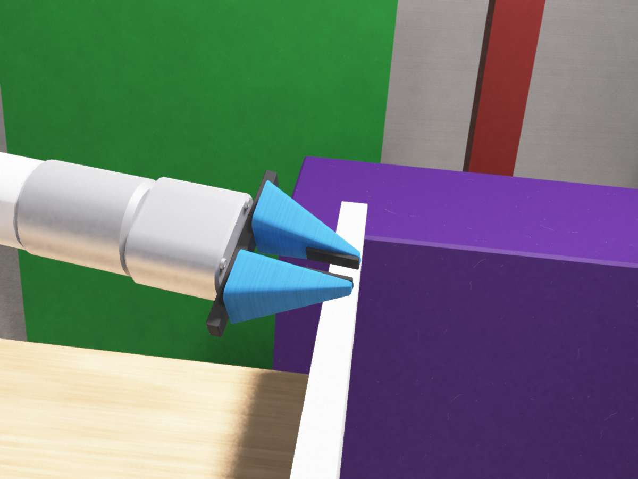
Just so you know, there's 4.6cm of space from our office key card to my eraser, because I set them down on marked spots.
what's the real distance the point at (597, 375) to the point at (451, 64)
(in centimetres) 182.1
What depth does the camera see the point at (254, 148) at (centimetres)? 140.5
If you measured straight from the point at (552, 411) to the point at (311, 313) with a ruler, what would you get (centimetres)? 34.5
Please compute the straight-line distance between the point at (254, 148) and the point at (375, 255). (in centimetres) 46.6
